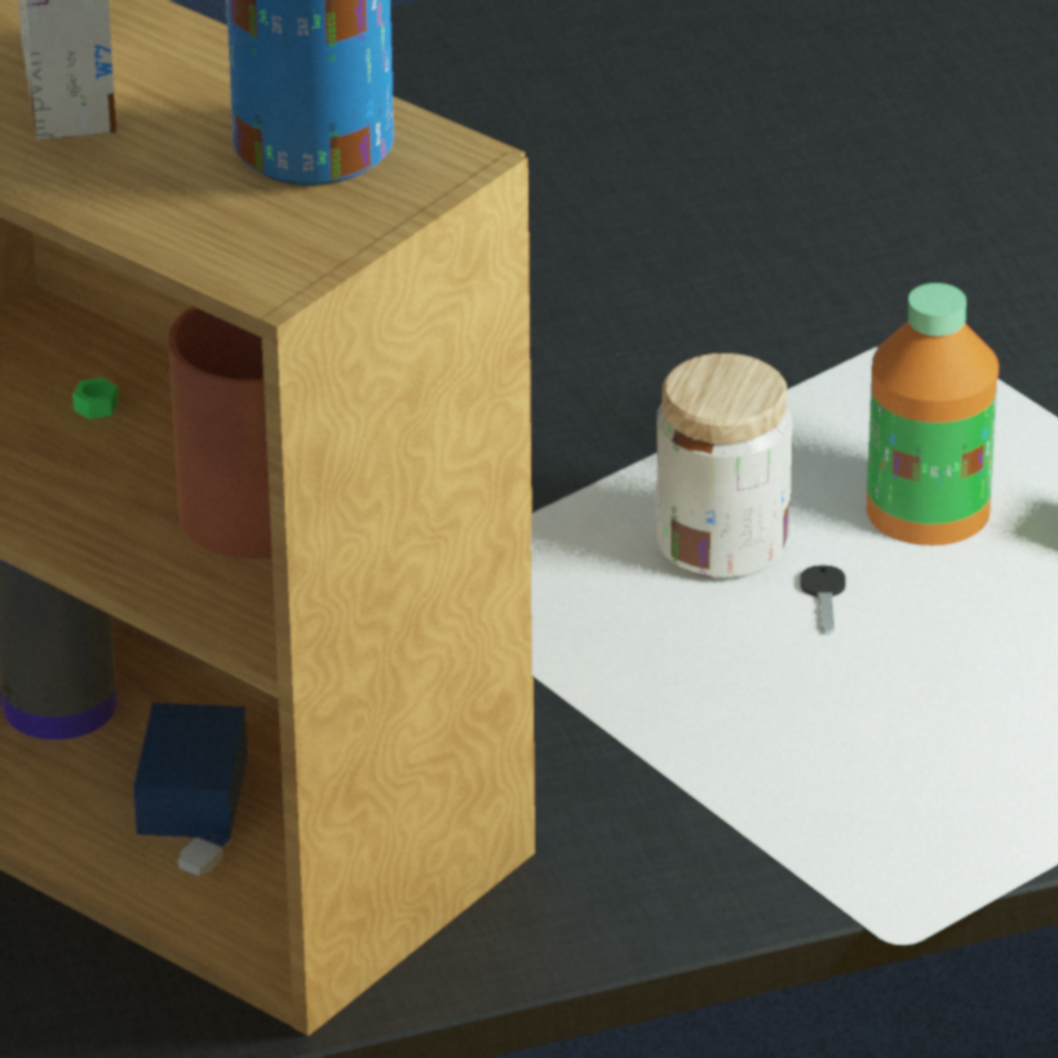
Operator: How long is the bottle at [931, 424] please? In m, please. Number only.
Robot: 0.15
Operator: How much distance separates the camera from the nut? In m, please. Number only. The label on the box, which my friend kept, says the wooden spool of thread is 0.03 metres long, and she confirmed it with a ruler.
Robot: 2.69
